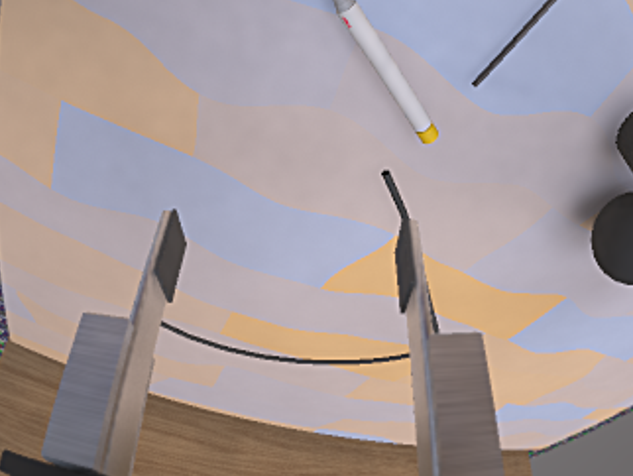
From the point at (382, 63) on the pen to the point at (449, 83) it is 3.7 cm.
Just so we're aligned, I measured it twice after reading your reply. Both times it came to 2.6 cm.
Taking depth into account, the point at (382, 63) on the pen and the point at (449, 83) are 2.6 cm apart.
